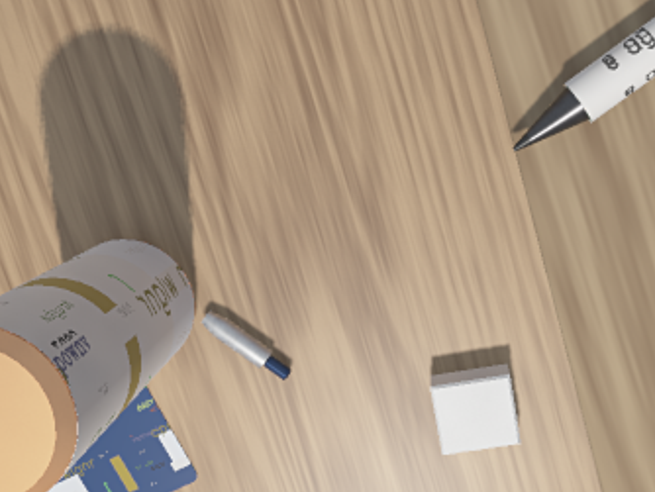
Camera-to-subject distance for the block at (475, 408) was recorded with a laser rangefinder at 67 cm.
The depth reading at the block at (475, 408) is 67 cm.
